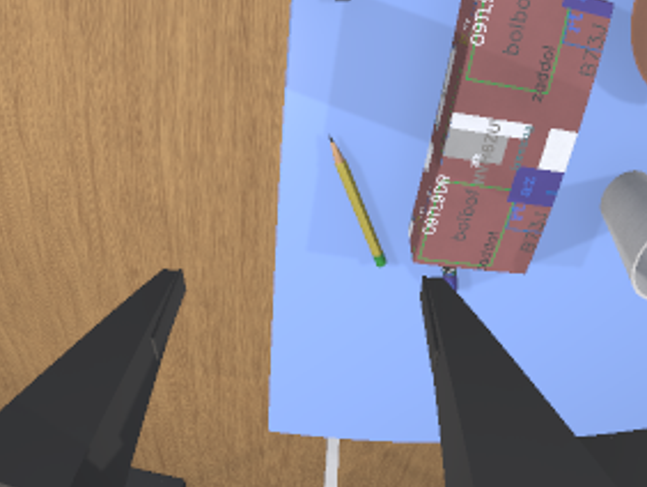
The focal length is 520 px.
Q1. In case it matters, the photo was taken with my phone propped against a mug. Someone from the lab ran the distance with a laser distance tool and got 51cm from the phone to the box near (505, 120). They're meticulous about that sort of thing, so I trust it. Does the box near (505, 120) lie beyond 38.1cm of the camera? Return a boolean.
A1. true

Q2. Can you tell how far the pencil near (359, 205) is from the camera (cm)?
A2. 64.8cm

